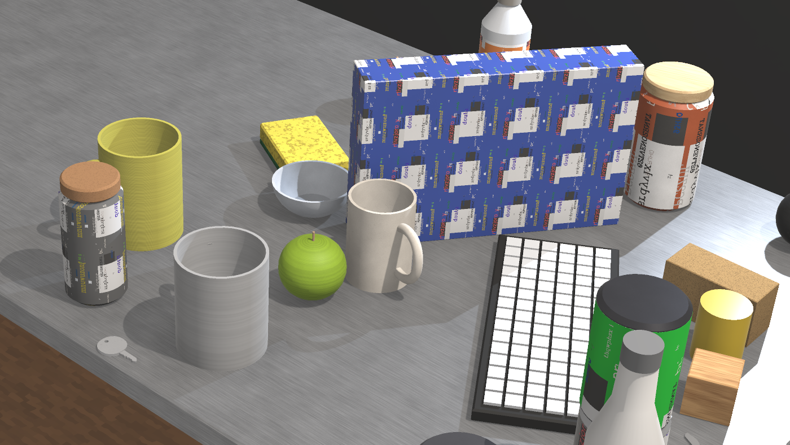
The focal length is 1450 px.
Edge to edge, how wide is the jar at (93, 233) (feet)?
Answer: Roughly 0.2 ft.
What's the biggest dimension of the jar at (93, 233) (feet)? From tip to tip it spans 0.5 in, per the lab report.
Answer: Roughly 0.5 ft. The 0.5 in figure must have the wrong number or unit.
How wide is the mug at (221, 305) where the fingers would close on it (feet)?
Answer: Roughly 0.3 ft.
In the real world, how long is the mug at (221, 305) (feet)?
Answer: Roughly 0.4 ft.
